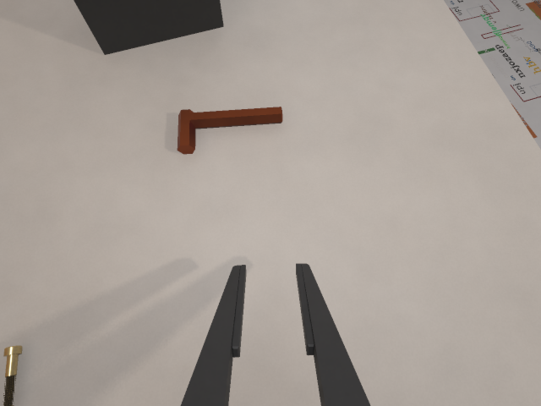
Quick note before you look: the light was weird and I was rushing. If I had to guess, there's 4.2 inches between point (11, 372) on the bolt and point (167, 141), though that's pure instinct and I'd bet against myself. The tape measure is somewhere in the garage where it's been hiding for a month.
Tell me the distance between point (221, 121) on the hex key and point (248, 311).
Looks like 4 inches.
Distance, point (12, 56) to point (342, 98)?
Roughly 8.3 inches in a straight line.
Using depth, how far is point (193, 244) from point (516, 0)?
60.8 inches or so.
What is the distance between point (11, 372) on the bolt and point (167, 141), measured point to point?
4.9 inches
